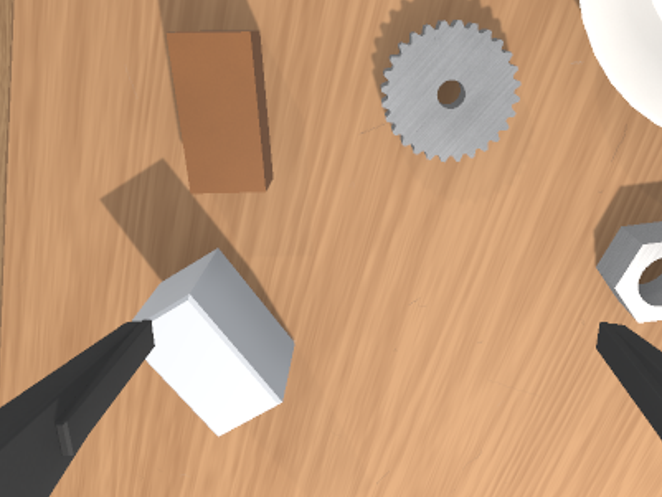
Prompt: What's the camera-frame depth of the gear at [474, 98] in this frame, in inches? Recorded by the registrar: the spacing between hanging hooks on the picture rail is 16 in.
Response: about 7.7 in

